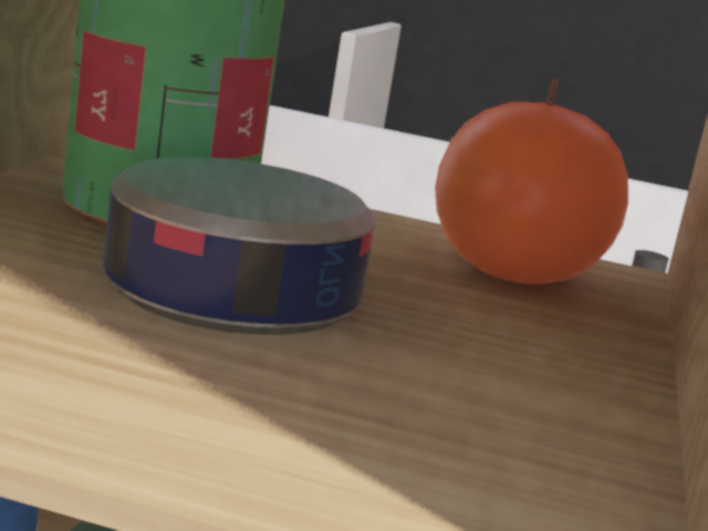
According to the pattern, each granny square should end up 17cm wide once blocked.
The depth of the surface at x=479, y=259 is 41.6cm.
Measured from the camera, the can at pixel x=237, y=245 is 32.2cm away.
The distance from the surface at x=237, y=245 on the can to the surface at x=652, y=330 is 16.4cm.
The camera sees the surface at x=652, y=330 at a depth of 40.2cm.
